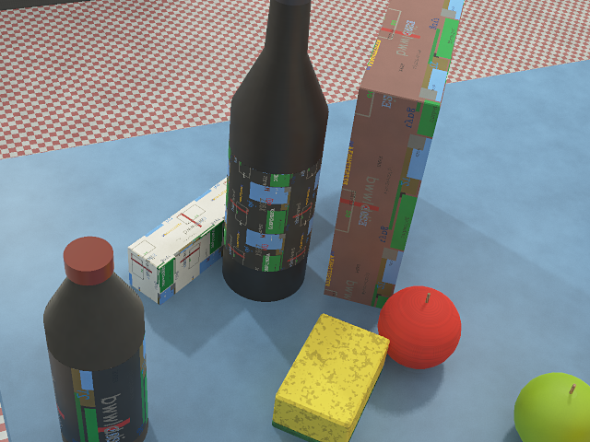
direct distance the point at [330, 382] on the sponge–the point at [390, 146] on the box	18.7cm
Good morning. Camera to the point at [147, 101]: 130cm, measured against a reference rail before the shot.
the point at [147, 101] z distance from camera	130cm
